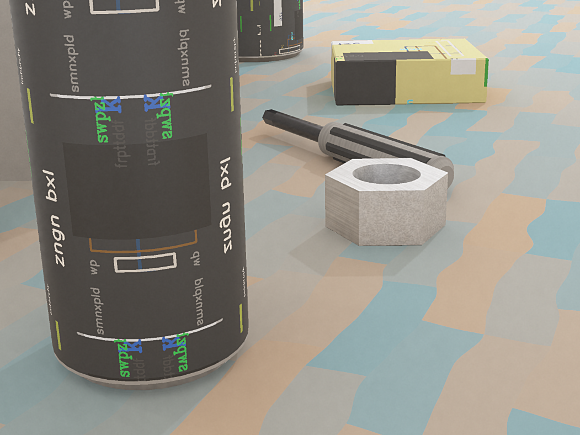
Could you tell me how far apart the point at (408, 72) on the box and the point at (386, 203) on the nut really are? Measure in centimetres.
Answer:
Approx. 21.7 centimetres.
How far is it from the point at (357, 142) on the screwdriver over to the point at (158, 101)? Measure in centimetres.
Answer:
Approx. 20 centimetres.
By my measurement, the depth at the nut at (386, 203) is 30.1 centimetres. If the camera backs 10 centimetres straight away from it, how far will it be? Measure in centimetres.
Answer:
40.1 centimetres.
